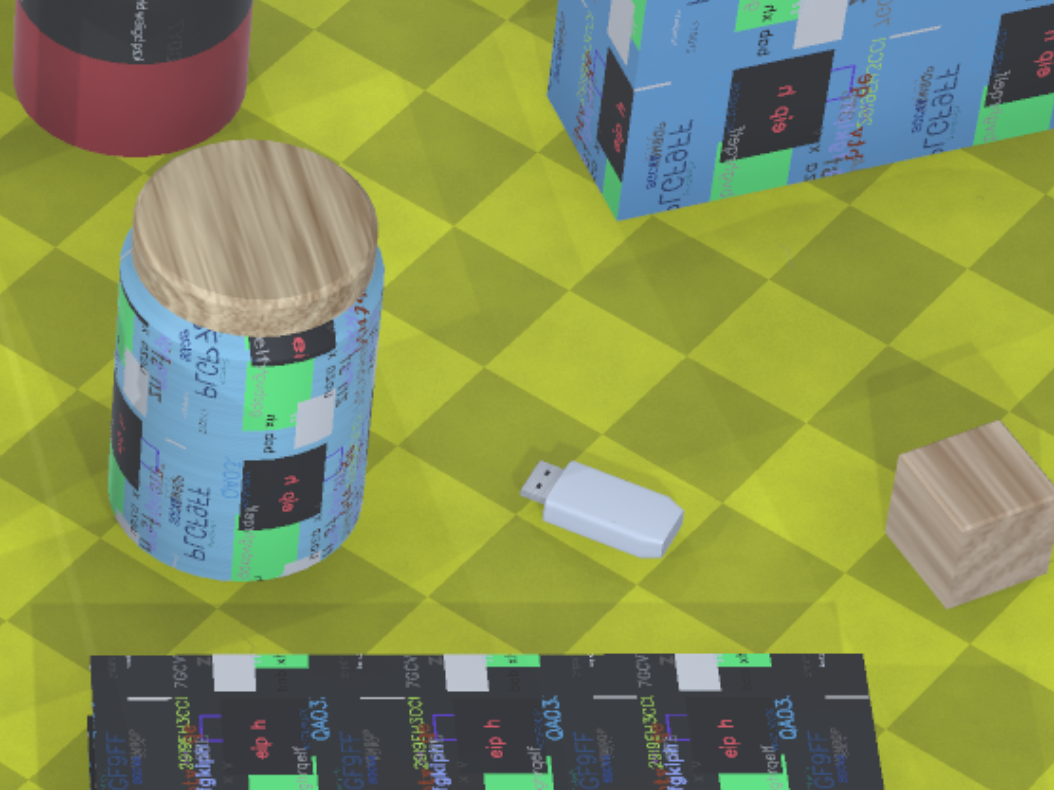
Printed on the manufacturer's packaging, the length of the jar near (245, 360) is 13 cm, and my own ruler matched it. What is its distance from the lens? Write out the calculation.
Actual size ≈ 13.0 cm (your figure)
Endpoints: (233, 581), (259, 140)
Size in the image = √((259 − 233)² + (581 − 140)²) = 442 px
Focal length ≈ 6400 px
Depth = focal length × actual size / size in the image = 6400 × 13.0 / 442 = 188.2 cm
